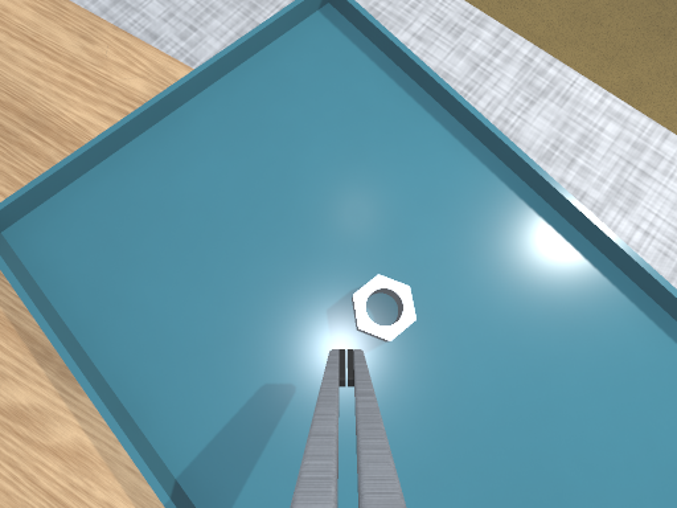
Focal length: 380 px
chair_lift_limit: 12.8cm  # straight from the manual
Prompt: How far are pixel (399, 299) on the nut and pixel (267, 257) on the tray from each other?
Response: 6.7cm

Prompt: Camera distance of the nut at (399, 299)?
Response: 17.1cm

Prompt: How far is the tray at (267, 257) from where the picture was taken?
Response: 18.7cm

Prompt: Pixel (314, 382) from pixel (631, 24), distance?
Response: 171.7cm

